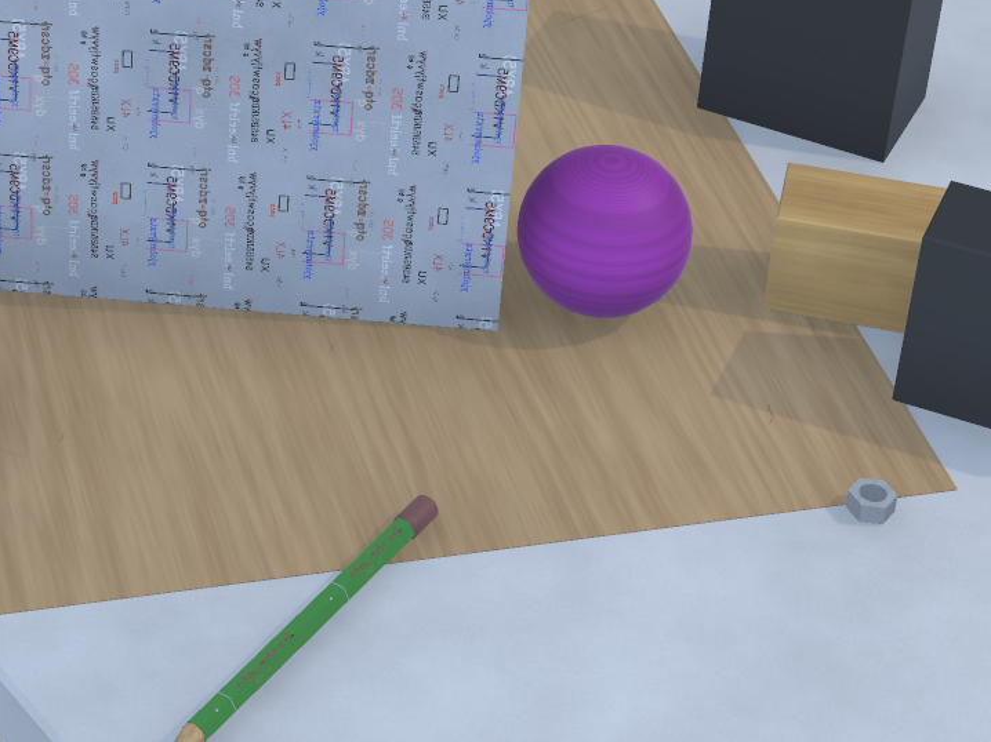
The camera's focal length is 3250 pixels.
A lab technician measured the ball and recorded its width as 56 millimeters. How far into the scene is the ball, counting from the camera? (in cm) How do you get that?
Physical size ~ 5.6 cm (from the question)
Edge pixels: (542, 169), (665, 292)
Apparent size = sqrt((665 - 542)**2 + (292 - 169)**2) = 174 px
Depth = focal length * physical size / apparent size = 3250 * 5.6 / 174 = 104.6 cm
